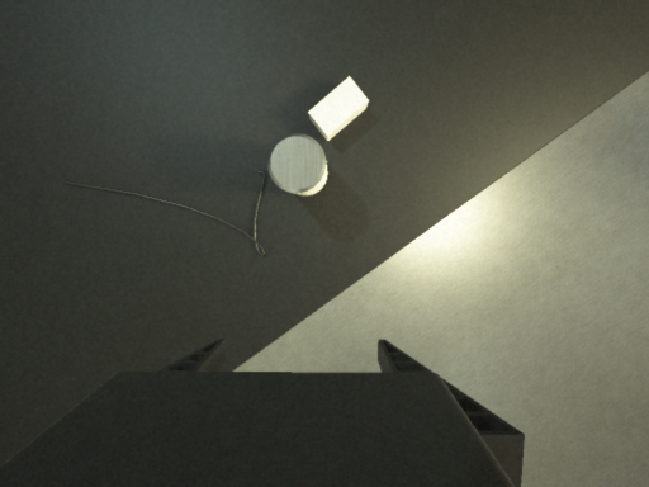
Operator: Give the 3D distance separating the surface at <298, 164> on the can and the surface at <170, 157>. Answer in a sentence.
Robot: The distance is about 236 millimetres.
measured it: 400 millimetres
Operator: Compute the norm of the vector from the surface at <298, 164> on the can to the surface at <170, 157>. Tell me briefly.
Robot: From what you told me, 400 millimetres.
